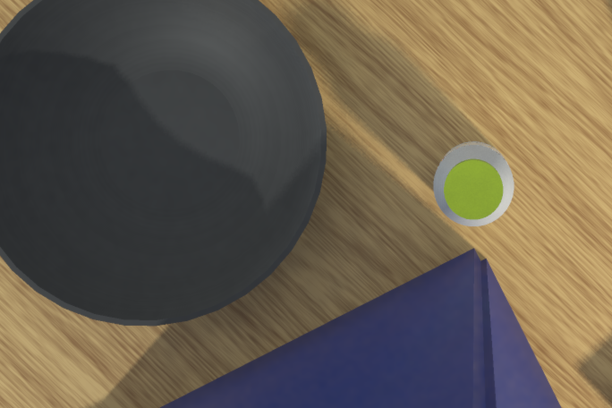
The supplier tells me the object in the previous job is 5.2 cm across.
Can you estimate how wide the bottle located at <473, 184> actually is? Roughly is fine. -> 4 cm or so.
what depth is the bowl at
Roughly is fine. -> It's roughly 67 cm from the lens.
